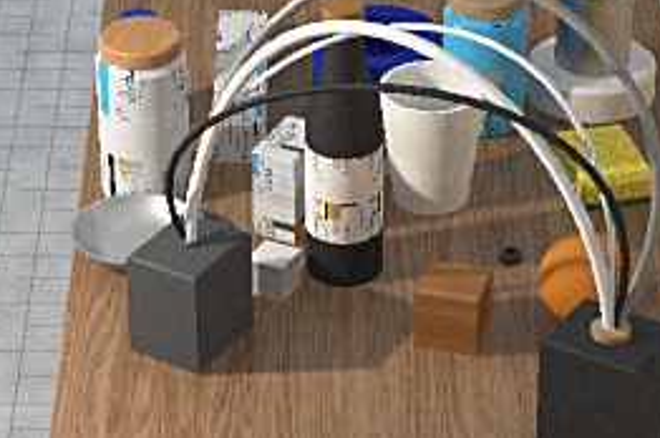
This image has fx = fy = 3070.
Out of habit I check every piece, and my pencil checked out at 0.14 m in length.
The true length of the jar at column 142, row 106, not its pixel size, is 0.14 m.
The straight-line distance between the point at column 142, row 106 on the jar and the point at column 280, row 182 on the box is 0.13 m.
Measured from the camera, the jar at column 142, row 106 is 2.43 m away.
